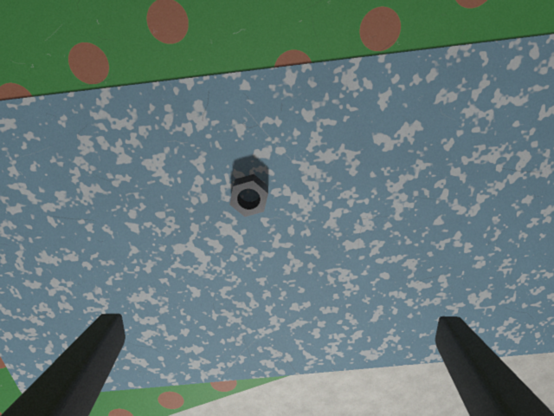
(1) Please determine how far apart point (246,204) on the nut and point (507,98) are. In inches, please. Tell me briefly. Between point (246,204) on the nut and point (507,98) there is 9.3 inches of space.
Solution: A string stretched from point (246,204) on the nut to point (507,98) would measure 9.3 inches.
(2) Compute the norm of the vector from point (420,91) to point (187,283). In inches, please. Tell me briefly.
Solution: In the real scene, point (420,91) and point (187,283) are separated by 11.1 inches, point to point.
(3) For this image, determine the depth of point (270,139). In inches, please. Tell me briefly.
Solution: Relative to the camera, point (270,139) sits at a depth of 13.7 inches.
